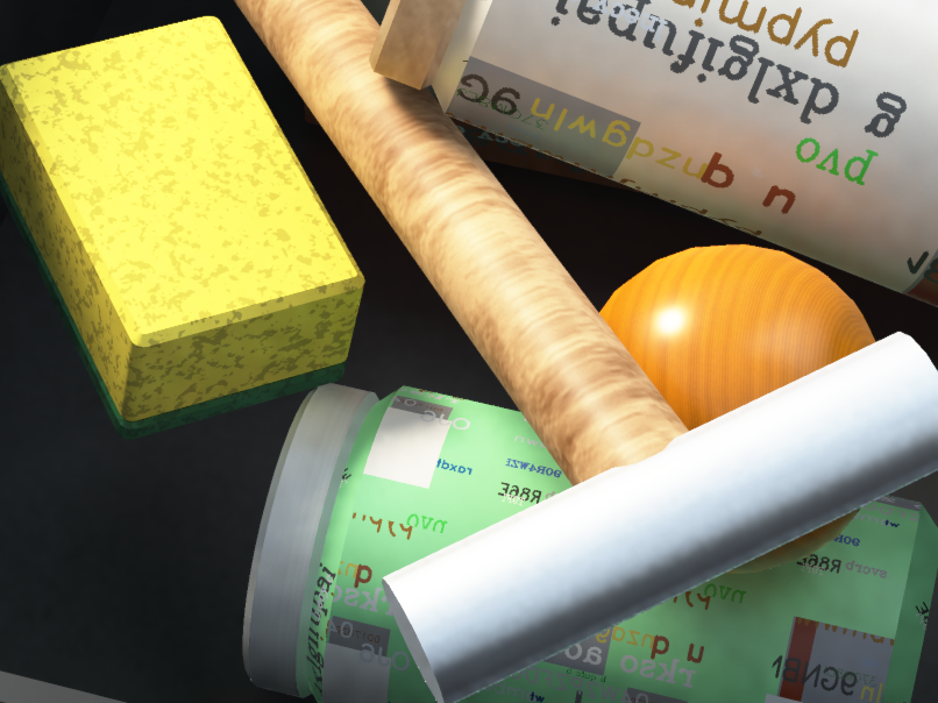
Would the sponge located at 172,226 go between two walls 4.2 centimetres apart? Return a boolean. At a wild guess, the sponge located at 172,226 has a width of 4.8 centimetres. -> False
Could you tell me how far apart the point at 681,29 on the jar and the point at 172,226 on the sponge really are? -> 12.3 centimetres
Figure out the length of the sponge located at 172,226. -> 9.2 centimetres
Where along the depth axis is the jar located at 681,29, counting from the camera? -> 68.3 centimetres
